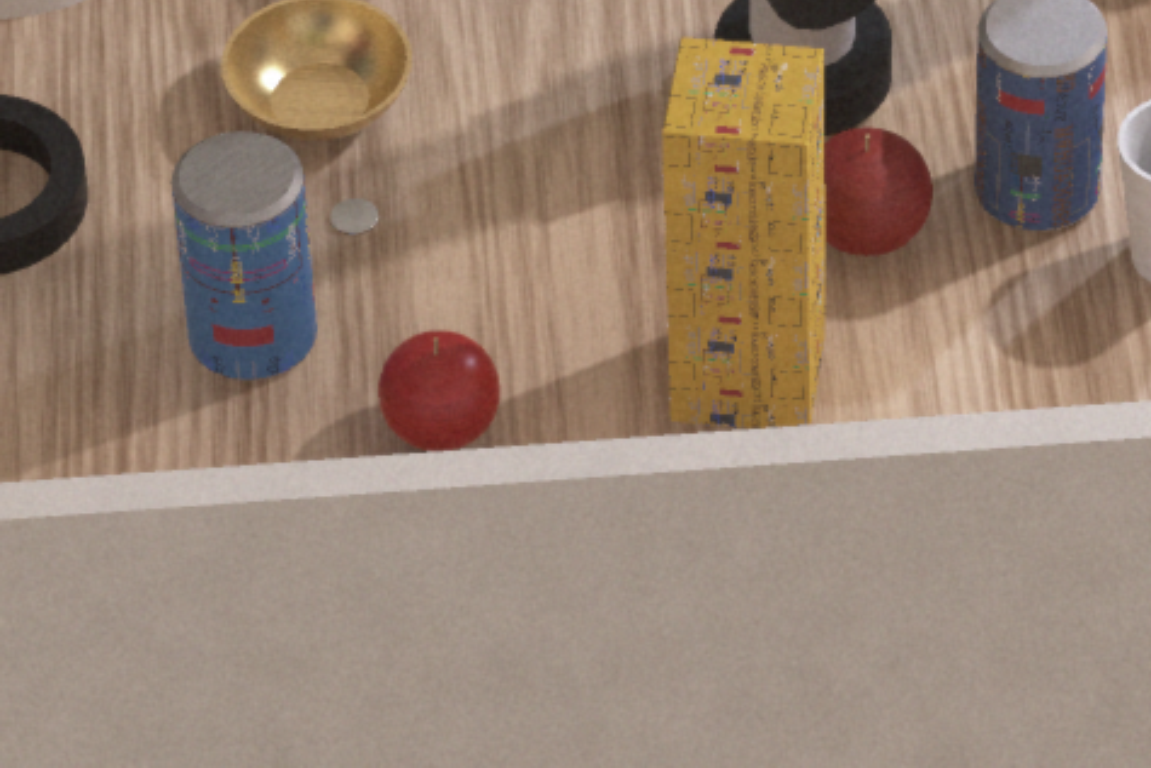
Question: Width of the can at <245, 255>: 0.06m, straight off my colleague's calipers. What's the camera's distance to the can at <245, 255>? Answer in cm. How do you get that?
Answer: Real span ≈ 6.0 cm (given)
Opposite edges: (181, 261), (309, 249)
Apparent span = √((309 − 181)² + (261 − 249)²) = 129 px
Focal length ≈ 6440 px
Depth = focal length × real span / apparent span = 6440 × 6.0 / 129 = 299.5 cm
